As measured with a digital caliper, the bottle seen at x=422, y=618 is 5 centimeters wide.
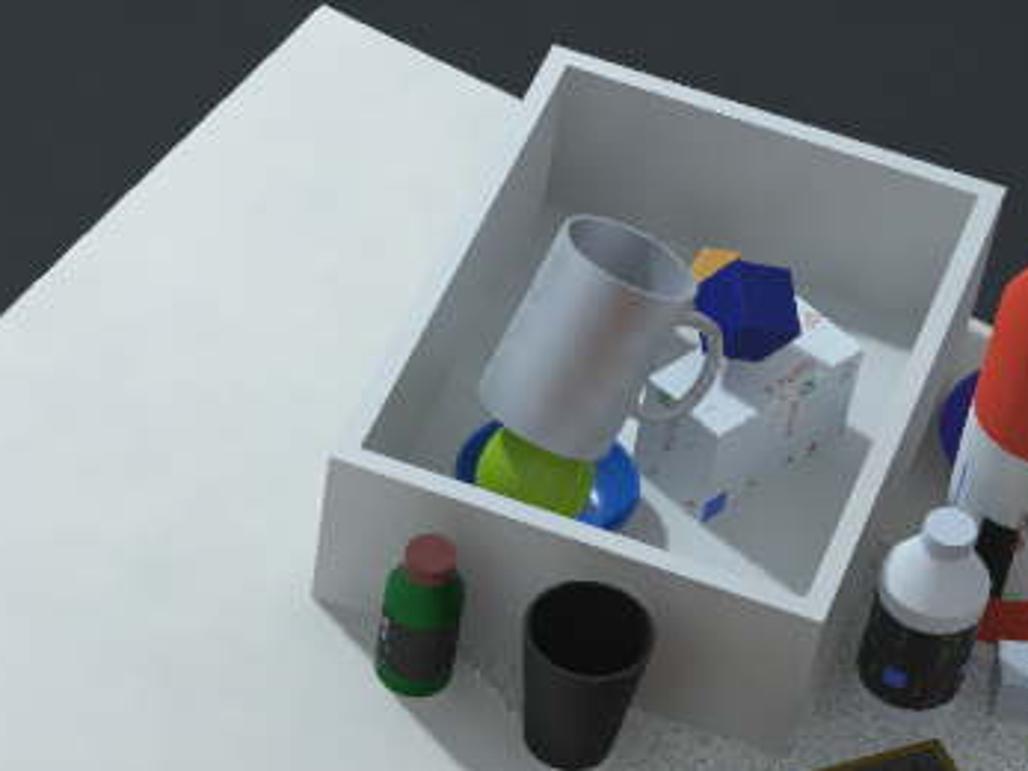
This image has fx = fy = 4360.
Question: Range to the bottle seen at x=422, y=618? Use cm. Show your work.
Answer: True span ≈ 5.0 cm, as given
Edges: (382, 608), (461, 622)
Apparent span = √((461 - 382)² + (622 - 608)²) = 80 px
Distance = focal length · true span / apparent span = 4360 · 5.0 / 80 = 272.5 cm
